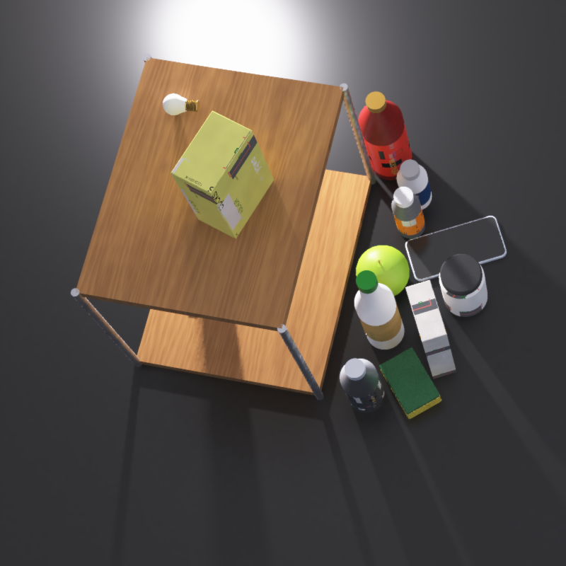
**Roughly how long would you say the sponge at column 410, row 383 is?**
Along its longest axis, the sponge at column 410, row 383 measures 0.3 feet.

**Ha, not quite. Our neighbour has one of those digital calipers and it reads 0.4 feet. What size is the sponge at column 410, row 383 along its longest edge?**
Along its longest axis, the sponge at column 410, row 383 measures 0.4 feet.

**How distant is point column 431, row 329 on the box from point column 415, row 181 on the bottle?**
A straight line from point column 415, row 181 on the bottle to point column 431, row 329 on the box would be 1.2 feet long.

